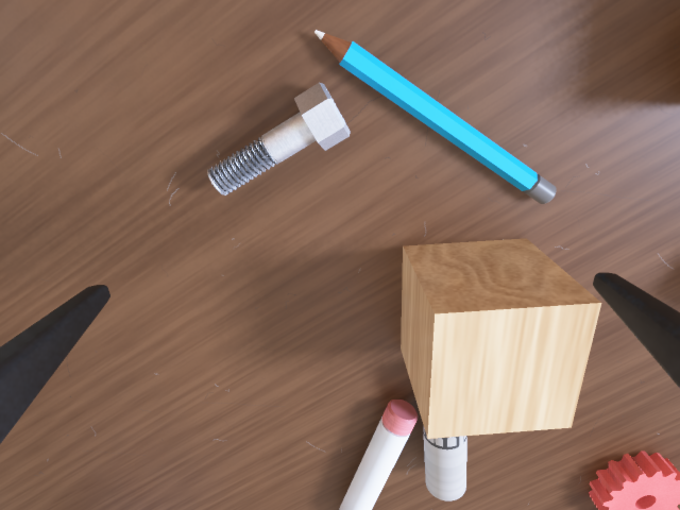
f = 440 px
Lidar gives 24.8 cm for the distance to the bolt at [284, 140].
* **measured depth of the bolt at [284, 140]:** 24.8 cm
